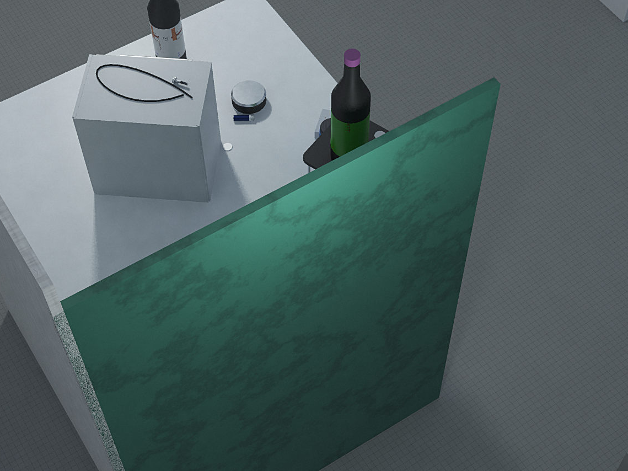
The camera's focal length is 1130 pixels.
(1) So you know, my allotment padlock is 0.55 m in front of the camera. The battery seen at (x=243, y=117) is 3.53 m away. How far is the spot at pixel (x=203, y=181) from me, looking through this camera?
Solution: Seen from the camera, the spot at pixel (x=203, y=181) lies at a depth of 3.29 m.
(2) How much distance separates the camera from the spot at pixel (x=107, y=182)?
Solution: In camera coordinates, the spot at pixel (x=107, y=182) has a depth of 3.33 m.
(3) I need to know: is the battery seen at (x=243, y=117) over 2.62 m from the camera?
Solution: yes
